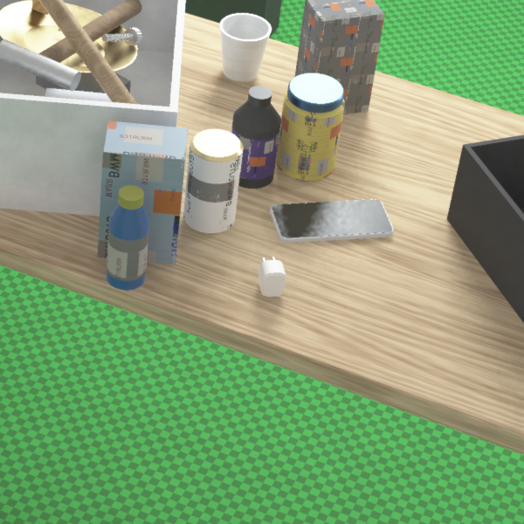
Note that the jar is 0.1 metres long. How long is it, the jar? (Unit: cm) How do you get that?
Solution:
True size = 10.0 cm (as stated)
Answer: 10.0 cm
